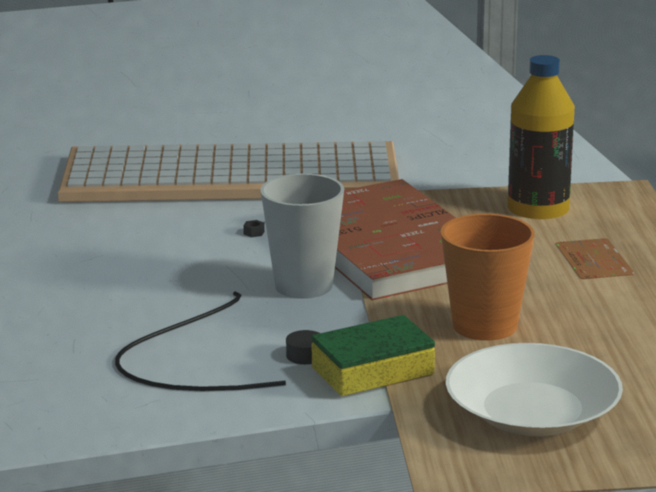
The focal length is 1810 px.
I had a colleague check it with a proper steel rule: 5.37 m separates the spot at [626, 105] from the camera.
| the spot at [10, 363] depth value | 1.88 m |
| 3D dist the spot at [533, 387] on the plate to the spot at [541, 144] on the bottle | 0.44 m |
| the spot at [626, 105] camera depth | 5.37 m |
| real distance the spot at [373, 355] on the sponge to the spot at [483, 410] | 0.12 m |
